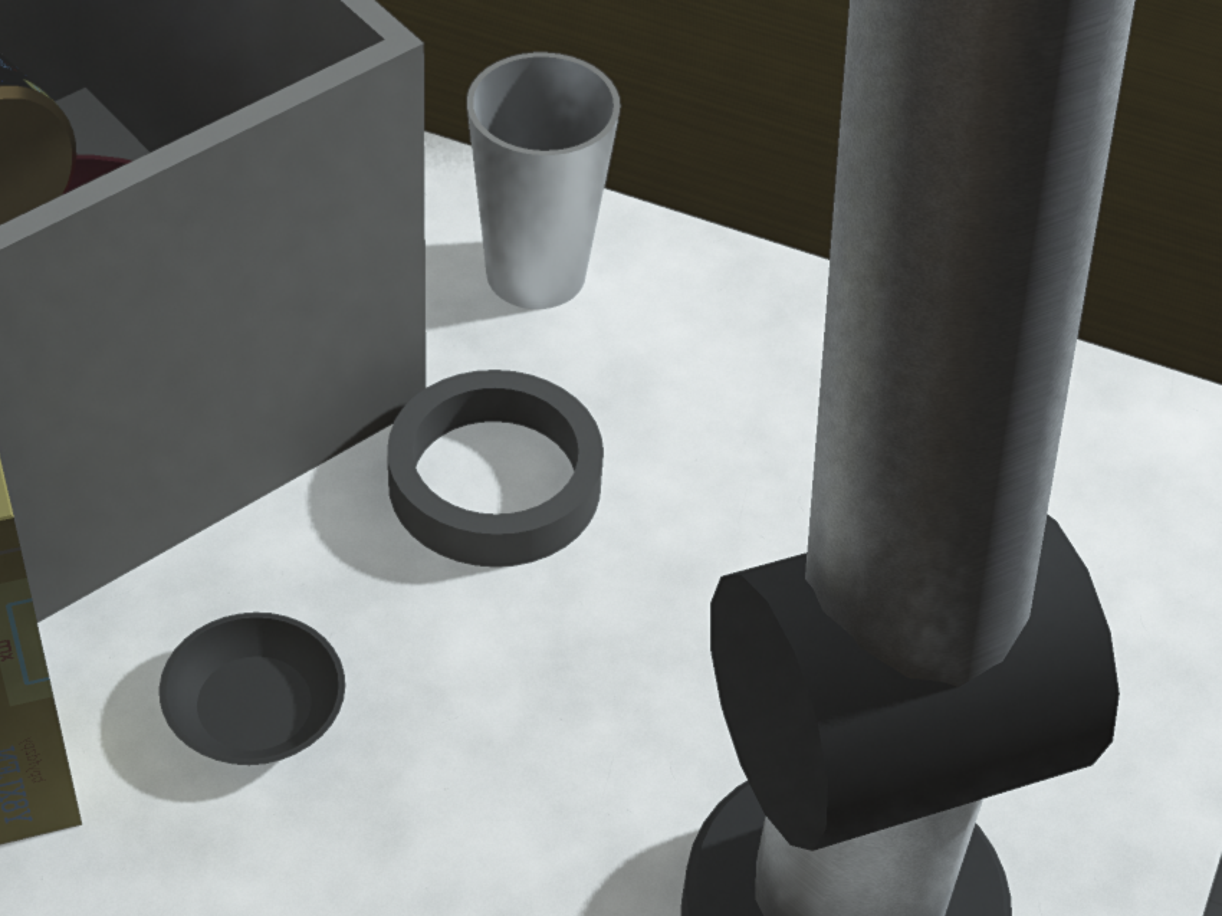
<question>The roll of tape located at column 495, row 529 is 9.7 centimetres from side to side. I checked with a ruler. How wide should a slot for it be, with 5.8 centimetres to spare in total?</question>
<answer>15.5 centimetres</answer>
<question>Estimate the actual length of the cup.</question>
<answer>Roughly 12.4 centimetres</answer>
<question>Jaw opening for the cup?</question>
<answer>Roughly 6 centimetres</answer>
